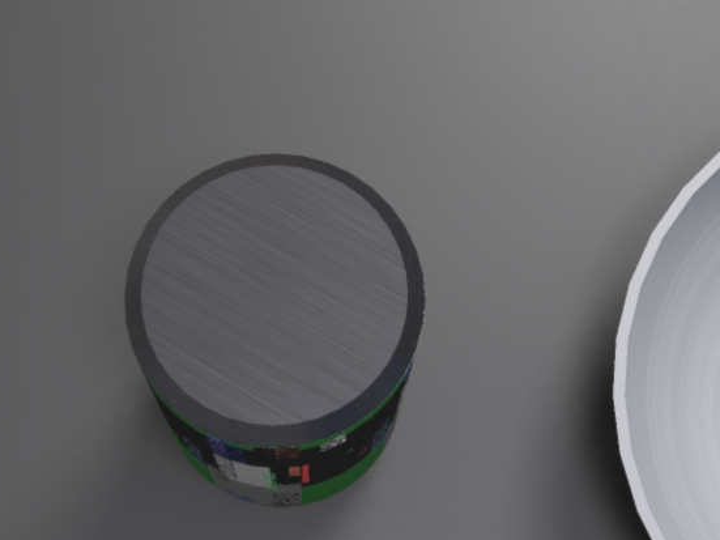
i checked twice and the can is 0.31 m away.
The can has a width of 0.05 m.
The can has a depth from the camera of 0.31 m.
